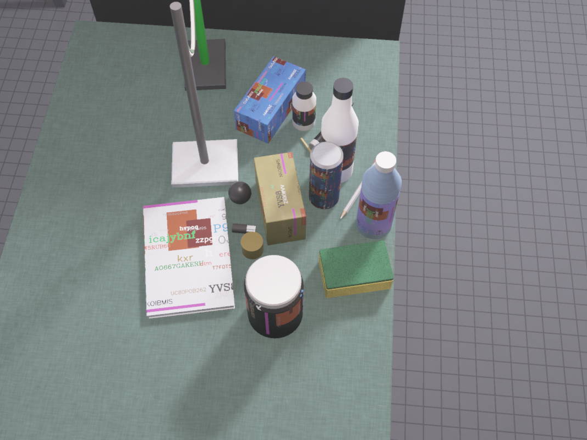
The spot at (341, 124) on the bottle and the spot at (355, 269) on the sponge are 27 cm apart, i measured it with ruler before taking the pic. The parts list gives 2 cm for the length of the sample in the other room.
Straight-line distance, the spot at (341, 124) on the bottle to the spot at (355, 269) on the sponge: 27 cm.
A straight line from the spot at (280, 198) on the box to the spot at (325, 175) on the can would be 10 cm long.
